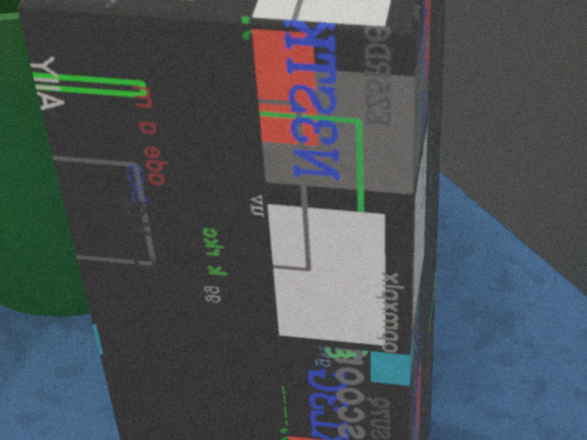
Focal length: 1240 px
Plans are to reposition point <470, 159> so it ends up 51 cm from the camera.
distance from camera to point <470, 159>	64 cm
